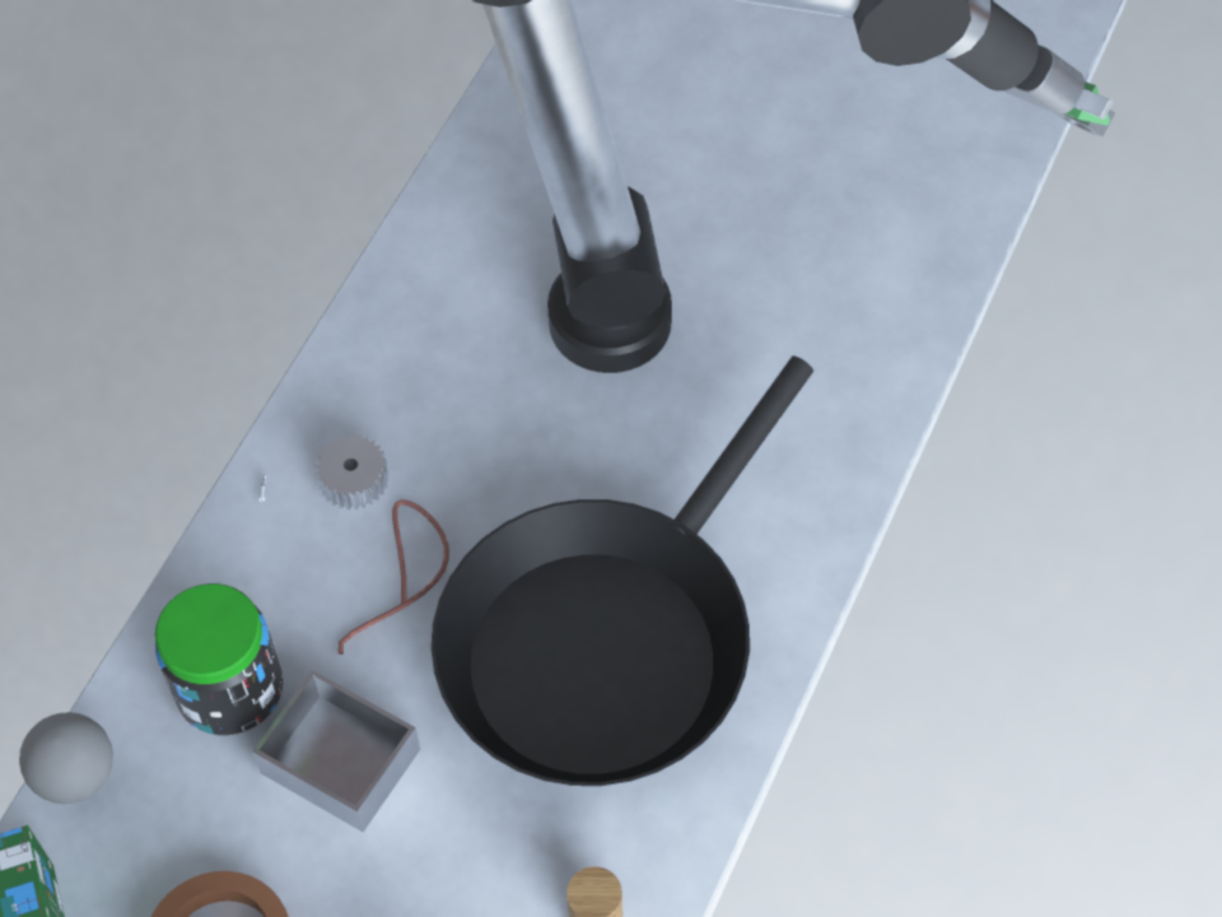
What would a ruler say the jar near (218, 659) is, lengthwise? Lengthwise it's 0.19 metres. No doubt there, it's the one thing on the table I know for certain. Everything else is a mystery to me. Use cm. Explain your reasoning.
Actual size = 19.0 cm (as stated)
Answer: 19.0 cm
